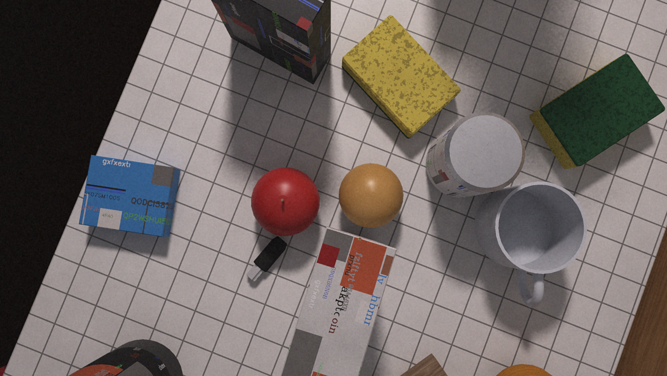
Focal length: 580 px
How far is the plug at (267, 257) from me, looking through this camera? Its depth is about 609 mm.
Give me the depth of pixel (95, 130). Approximately 1129 mm.
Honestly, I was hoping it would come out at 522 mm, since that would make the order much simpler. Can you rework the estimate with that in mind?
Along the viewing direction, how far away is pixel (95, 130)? Its depth is about 1129 mm.
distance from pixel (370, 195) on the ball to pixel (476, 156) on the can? Just about 107 mm.
